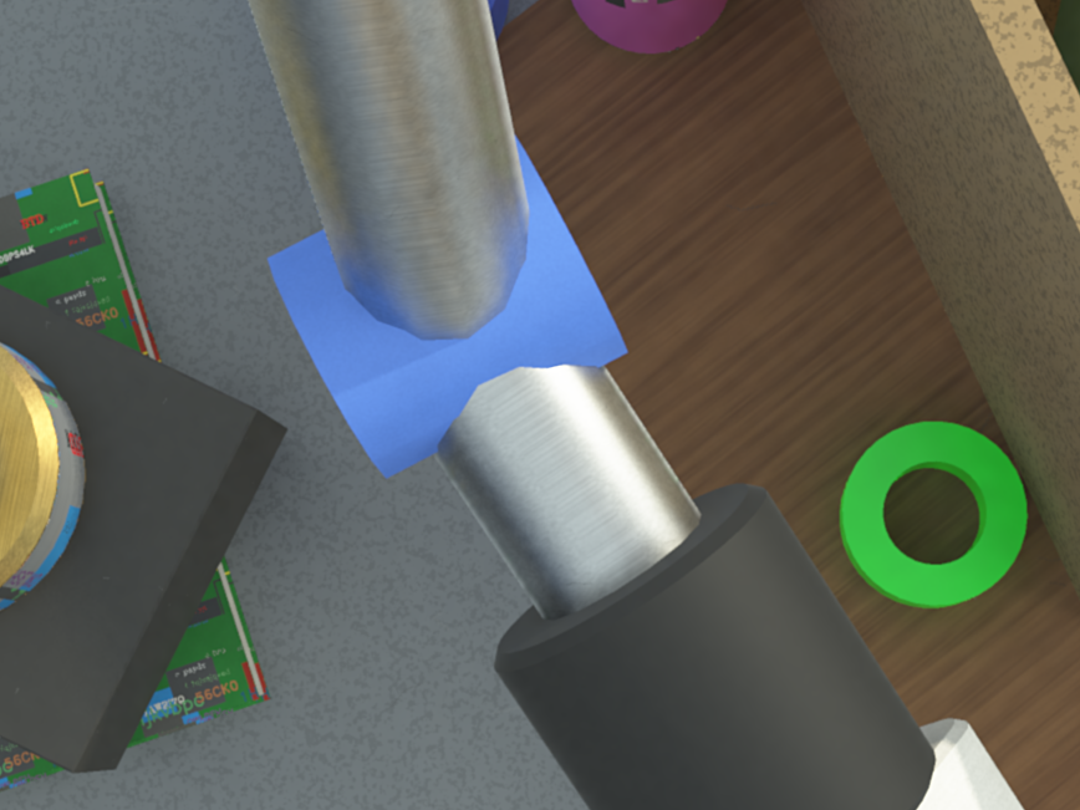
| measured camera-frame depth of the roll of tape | 28.1 in. |
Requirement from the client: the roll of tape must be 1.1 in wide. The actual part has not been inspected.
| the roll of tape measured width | 2.2 in. |
